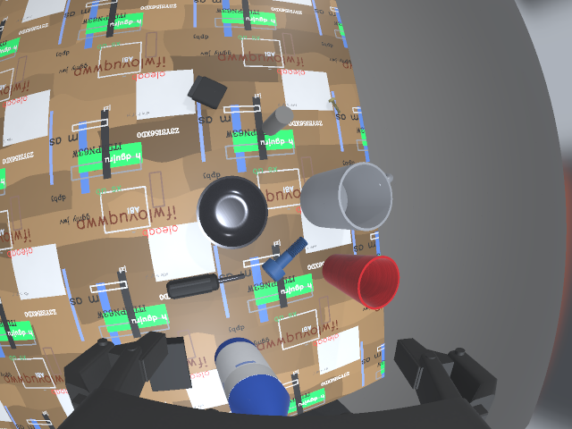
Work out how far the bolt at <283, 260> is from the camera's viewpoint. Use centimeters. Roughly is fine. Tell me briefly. The depth at the bolt at <283, 260> is 37 centimeters.
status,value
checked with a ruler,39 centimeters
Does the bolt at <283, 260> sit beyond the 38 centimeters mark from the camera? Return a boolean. True
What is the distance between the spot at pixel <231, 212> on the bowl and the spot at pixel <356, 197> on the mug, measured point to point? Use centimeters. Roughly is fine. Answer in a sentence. The straight-line distance between the spot at pixel <231, 212> on the bowl and the spot at pixel <356, 197> on the mug is 19 centimeters.
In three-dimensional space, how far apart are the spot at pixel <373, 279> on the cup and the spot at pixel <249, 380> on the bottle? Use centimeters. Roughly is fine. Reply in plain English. Straight-line distance, the spot at pixel <373, 279> on the cup to the spot at pixel <249, 380> on the bottle: 22 centimeters.
